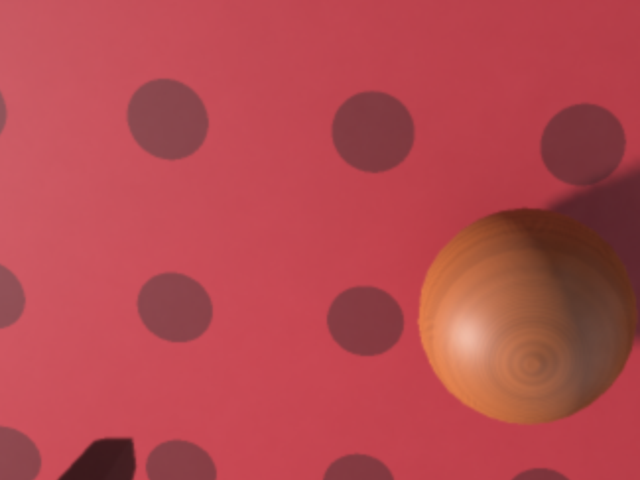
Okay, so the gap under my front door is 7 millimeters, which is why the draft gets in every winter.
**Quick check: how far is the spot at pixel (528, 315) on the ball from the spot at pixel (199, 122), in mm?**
About 77 millimeters.

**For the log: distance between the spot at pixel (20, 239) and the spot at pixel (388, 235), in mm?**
About 77 millimeters.

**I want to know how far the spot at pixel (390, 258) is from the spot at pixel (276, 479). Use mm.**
About 60 millimeters.

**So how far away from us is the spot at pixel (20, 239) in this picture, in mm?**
About 215 millimeters.

